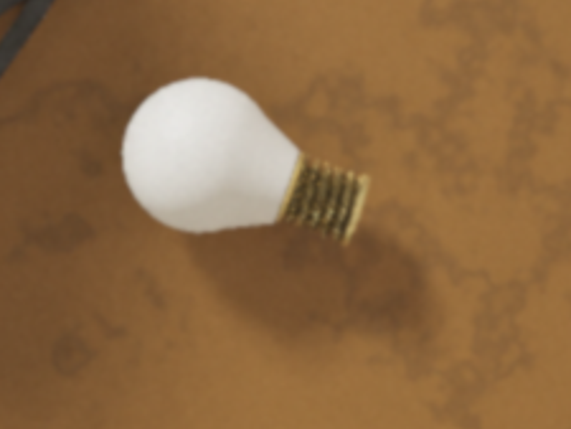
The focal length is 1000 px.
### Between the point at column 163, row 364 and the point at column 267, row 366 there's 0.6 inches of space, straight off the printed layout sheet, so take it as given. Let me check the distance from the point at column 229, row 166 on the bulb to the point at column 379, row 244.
1.2 inches.

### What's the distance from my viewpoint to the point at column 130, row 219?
5.7 inches.

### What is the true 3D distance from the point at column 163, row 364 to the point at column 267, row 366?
0.6 inches.

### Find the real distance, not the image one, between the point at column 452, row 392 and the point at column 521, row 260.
0.9 inches.

